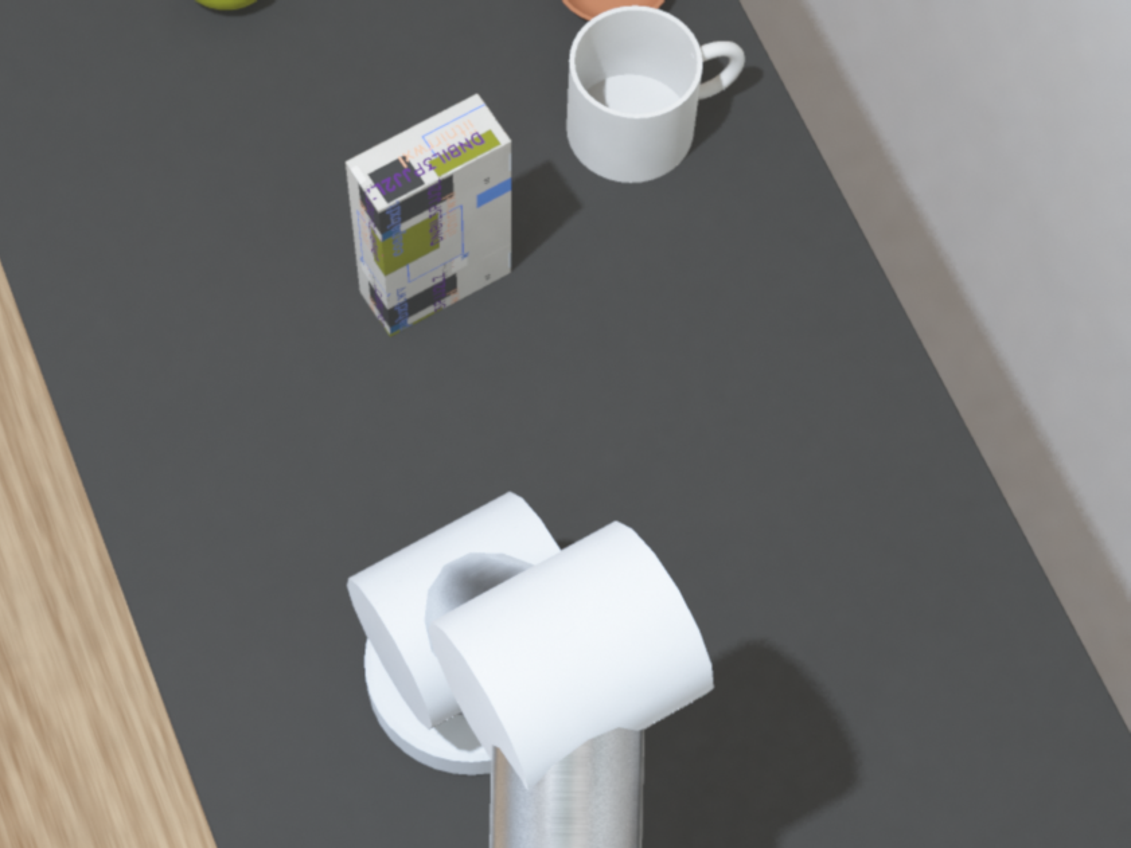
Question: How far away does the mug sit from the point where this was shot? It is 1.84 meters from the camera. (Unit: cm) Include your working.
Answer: Distance from the camera = 184.0 cm (given)
There's nothing to calculate: the depth is 184.0 cm.
